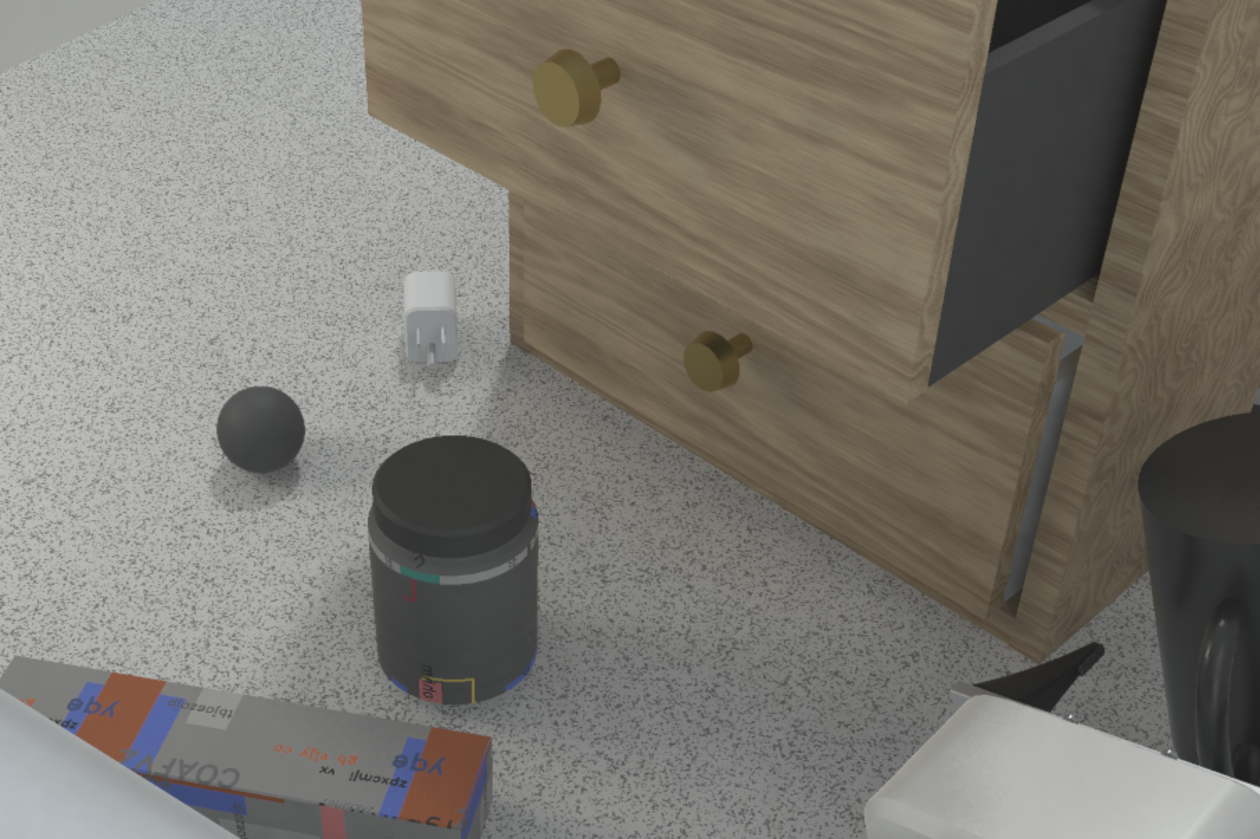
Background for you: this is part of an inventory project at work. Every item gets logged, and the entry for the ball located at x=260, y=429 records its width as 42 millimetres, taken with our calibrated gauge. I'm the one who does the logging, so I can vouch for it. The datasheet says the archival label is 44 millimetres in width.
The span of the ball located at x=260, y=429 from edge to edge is 42 millimetres.
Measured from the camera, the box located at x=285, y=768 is 667 millimetres away.
